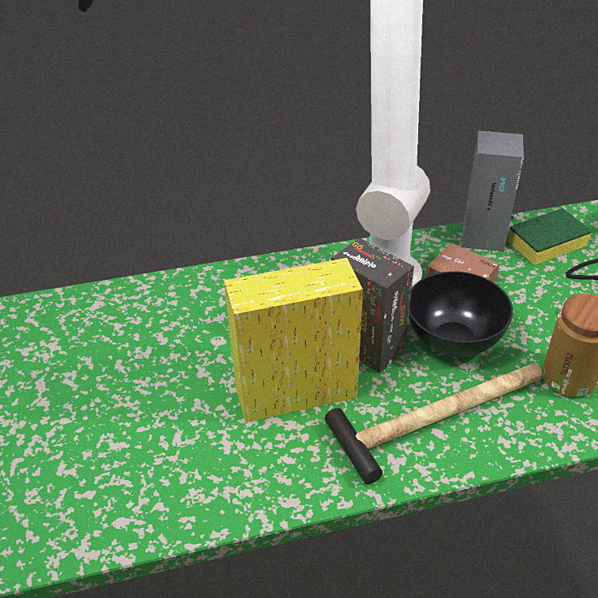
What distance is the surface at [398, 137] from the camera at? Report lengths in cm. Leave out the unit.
104

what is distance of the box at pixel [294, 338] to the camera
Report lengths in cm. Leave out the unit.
96.5

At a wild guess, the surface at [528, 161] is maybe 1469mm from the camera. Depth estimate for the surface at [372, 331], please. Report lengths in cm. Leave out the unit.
106.8

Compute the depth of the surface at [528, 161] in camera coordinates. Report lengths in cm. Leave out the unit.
299.6

